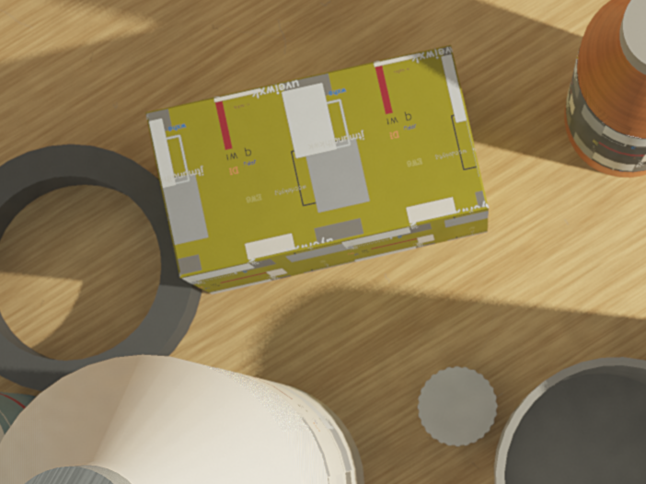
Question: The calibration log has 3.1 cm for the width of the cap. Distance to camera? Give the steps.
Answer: Actual span = 3.1 cm, as given
Opposite edges: (419, 410), (495, 402)
Span in the image = sqrt((495 - 419)**2 + (410 - 402)**2) = 76 px
Focal length ~ 1590 px
Distance = focal length * actual span / span in the image = 1590 * 3.1 / 76 = 64.9 cm
